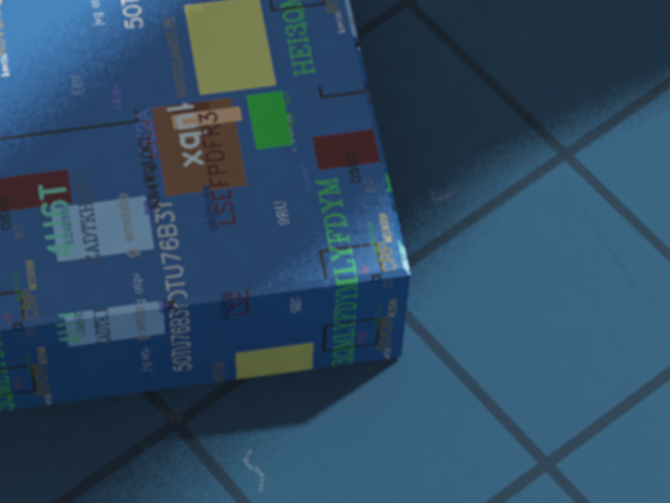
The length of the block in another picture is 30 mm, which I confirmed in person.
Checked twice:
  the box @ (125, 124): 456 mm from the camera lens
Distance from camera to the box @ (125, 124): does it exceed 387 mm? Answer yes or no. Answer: Yes
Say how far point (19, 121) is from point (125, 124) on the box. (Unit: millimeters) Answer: 21
